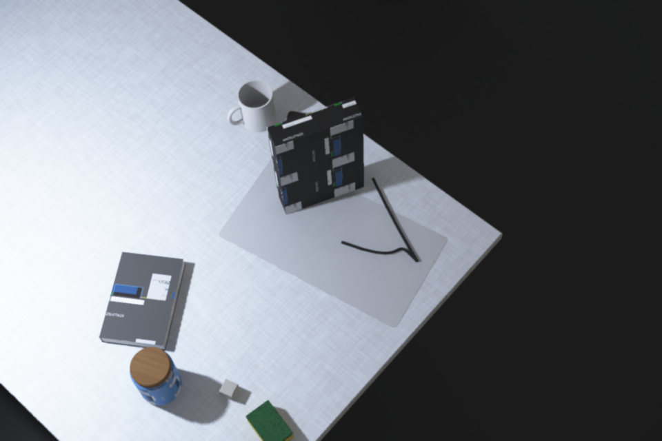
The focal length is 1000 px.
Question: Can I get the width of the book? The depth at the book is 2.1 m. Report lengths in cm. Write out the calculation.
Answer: Distance from the camera ≈ 210.0 cm, as given
Endpoints: (111, 293), (174, 308)
Size in pixels = √((174 - 111)² + (308 - 293)²) = 65 px
Physical size = distance from the camera × size in pixels / focal length = 210.0 × 65 / 1000 = 13.7 cm
